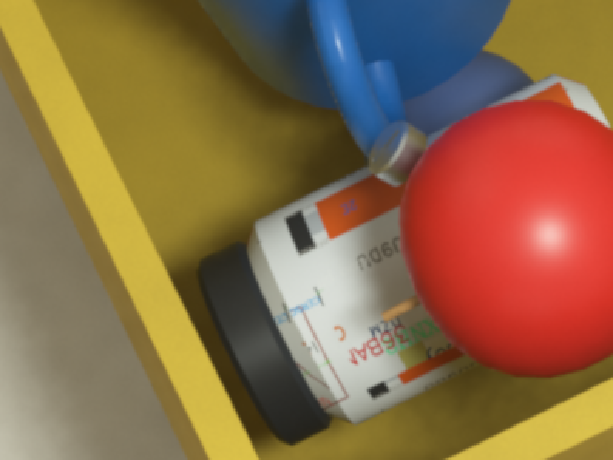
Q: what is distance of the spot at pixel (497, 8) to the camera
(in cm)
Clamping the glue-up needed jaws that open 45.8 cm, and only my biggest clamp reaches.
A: Around 65.9 centimetres.
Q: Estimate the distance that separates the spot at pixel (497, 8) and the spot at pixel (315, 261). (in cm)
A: About 9.8 centimetres apart.
